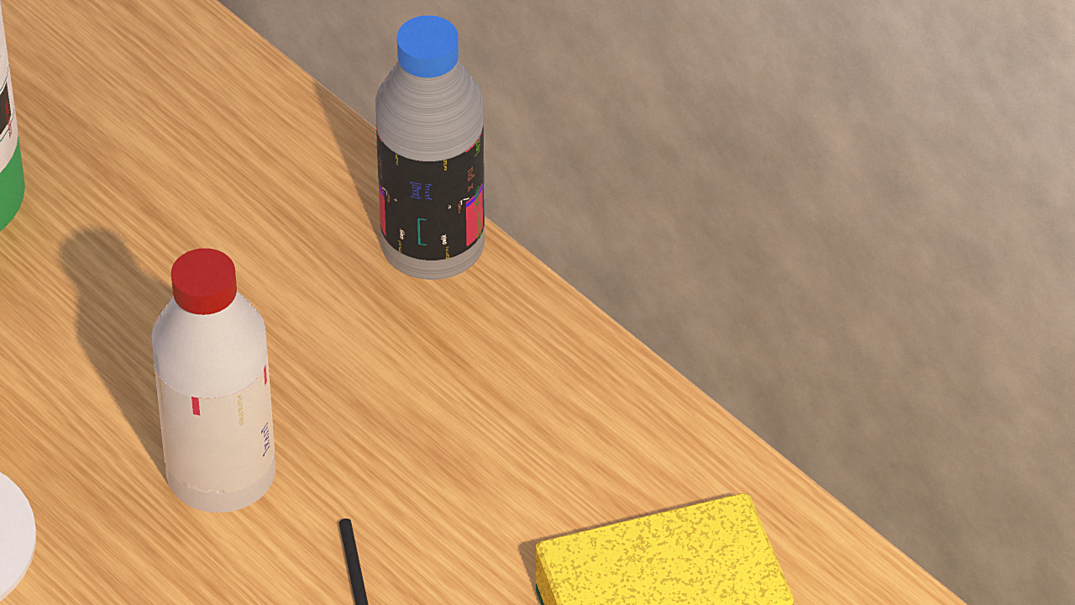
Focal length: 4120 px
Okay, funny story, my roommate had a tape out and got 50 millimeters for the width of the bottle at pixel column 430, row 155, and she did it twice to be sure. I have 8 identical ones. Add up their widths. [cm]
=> 40 cm.
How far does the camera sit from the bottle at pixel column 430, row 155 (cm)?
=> 193 cm.
